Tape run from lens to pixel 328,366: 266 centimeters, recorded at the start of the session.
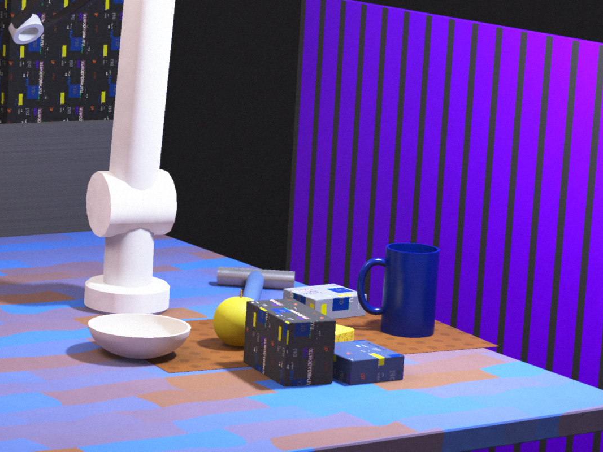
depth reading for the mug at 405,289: 292 centimeters.
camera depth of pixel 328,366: 266 centimeters.
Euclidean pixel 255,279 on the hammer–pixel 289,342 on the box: 48 centimeters.
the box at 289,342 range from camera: 263 centimeters.
